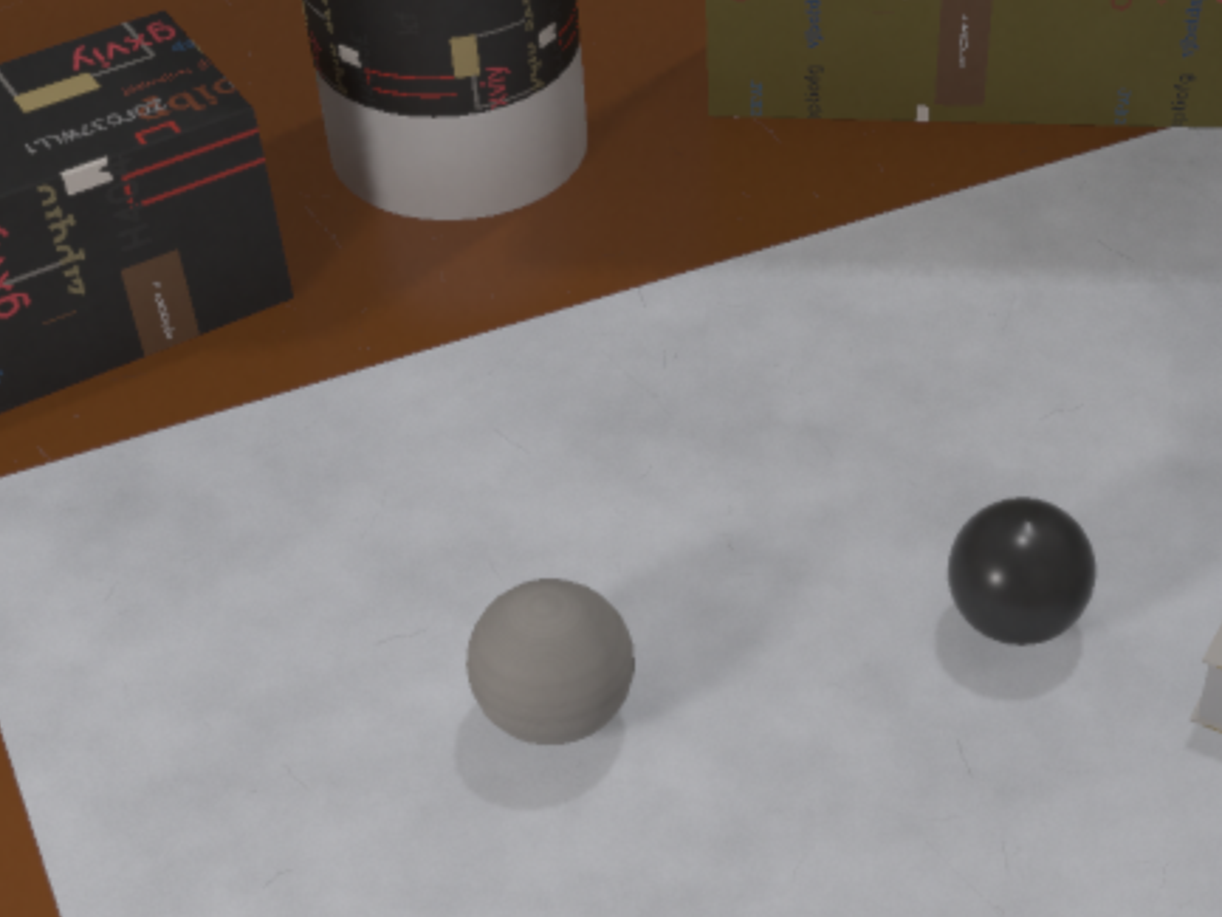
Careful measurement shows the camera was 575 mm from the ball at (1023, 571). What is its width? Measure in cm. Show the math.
Depth = 57.5 cm (your figure)
Edge pixels: (970, 519), (1074, 622)
Apparent size = sqrt((1074 - 970)^2 + (622 - 519)^2) = 146 px
Focal length: about 2170 px
Physical size = depth * apparent size / focal length = 57.5 * 146 / 2170 = 3.9 cm
